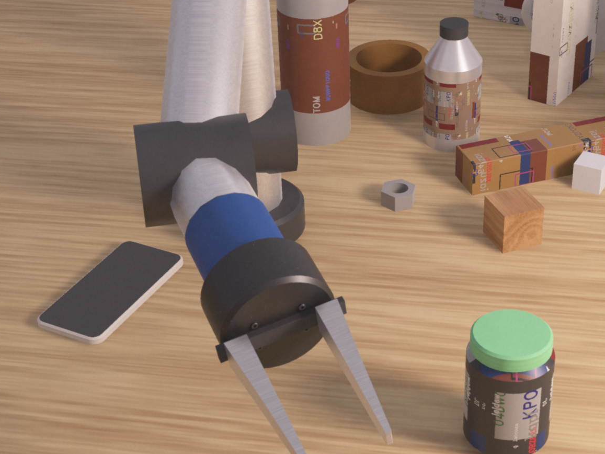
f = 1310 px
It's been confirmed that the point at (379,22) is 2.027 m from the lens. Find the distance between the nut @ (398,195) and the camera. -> The camera is 1.559 m from the nut @ (398,195).
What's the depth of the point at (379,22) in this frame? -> 2.027 m, as you mentioned.
